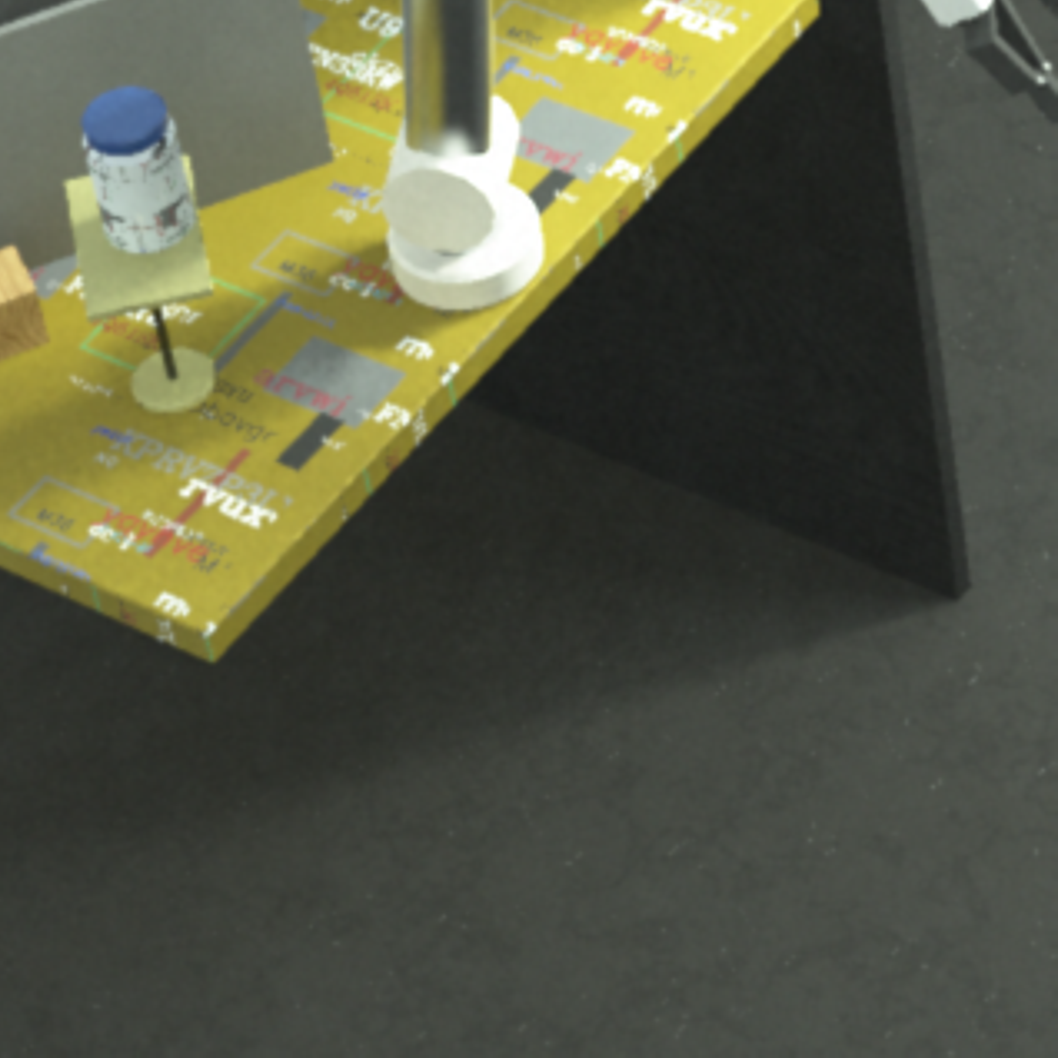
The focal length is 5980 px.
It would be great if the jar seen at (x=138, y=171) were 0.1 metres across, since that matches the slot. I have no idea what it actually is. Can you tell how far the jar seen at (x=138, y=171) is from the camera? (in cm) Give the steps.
Real size ≈ 6.2 cm
Edges: (95, 180), (182, 158)
Size in the image = sqrt((182 - 95)^2 + (180 - 158)^2) = 90 px
Distance = focal length * real size / size in the image = 5980 * 6.2 / 90 = 412.0 cm
